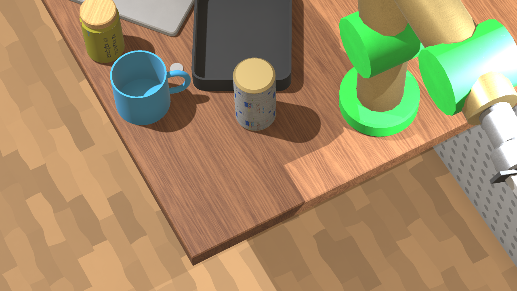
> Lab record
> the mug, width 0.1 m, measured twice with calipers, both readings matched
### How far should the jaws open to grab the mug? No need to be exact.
0.1 m.

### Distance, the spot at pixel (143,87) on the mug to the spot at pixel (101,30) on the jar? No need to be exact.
Roughly 0.1 m.

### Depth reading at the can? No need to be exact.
Roughly 1.9 m.

